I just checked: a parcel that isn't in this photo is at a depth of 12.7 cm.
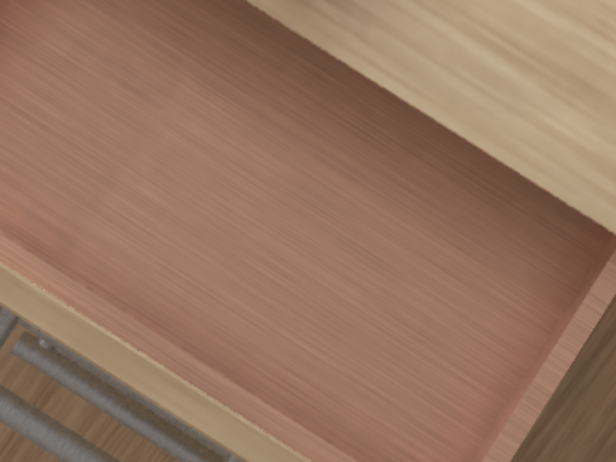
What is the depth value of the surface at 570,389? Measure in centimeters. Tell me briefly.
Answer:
The camera is 130.3cm from the surface at 570,389.
